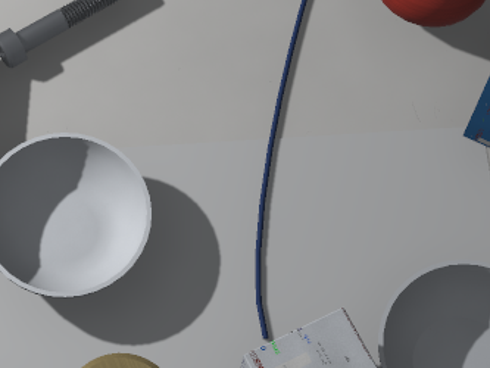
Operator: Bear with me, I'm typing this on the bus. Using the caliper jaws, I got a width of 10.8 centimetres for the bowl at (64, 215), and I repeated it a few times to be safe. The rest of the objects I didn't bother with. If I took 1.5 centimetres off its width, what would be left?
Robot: 9.3 centimetres
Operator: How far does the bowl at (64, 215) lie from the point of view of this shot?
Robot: 118.8 centimetres
